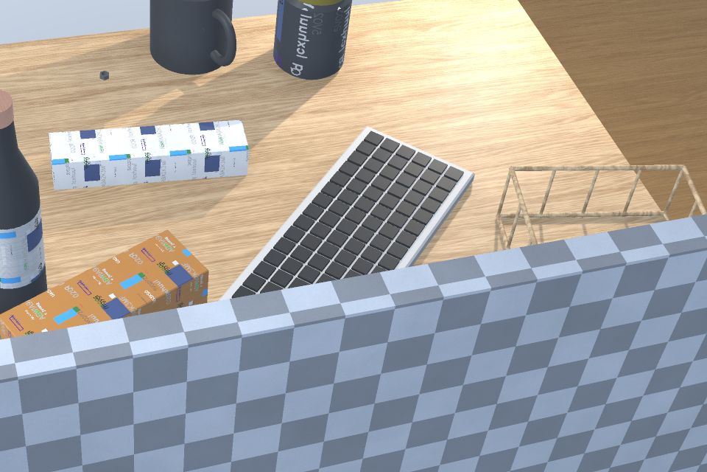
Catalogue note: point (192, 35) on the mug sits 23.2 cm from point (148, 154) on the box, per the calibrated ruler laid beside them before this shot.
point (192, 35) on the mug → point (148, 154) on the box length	23.2 cm.
